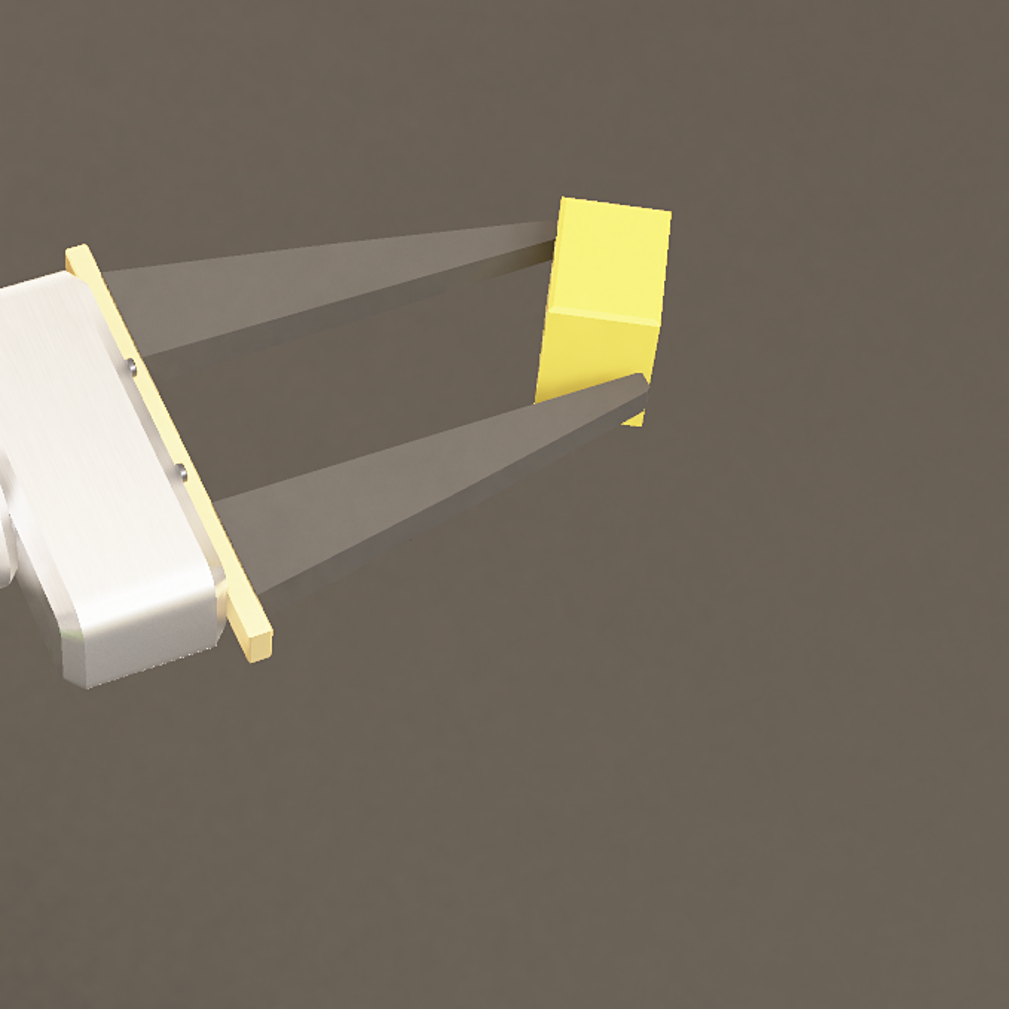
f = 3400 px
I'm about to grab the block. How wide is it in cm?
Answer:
2.9 cm
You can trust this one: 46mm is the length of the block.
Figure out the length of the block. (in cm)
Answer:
4.6 cm
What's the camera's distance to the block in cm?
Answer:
85.3 cm
